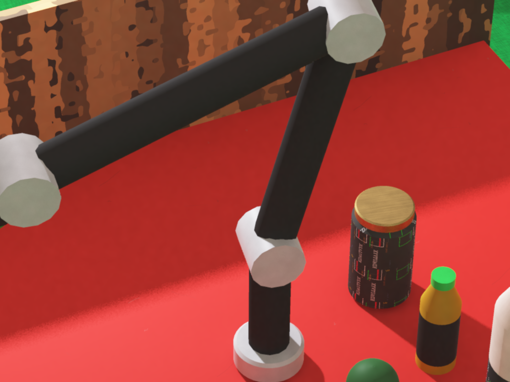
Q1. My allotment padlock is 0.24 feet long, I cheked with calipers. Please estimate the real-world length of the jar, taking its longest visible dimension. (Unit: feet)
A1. 0.5

